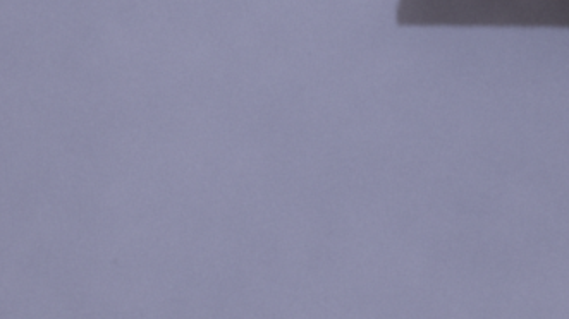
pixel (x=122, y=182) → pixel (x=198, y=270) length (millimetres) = 36
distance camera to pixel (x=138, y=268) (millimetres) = 162
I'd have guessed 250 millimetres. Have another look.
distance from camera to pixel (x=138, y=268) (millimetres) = 162
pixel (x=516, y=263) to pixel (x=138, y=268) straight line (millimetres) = 119
